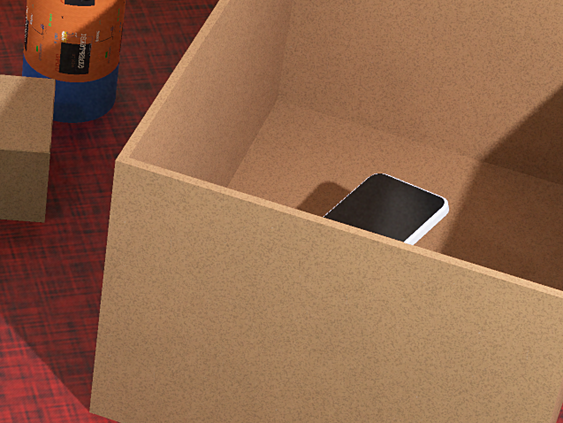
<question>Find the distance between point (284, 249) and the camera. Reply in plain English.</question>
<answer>I'd say 1.4 m.</answer>
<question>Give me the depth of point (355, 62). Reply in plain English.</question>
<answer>Close to 1.79 m.</answer>
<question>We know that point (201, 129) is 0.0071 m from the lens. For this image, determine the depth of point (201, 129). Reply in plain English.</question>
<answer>It looks closer to 1.59 m, so I'd double-check that 0.0071 m.</answer>
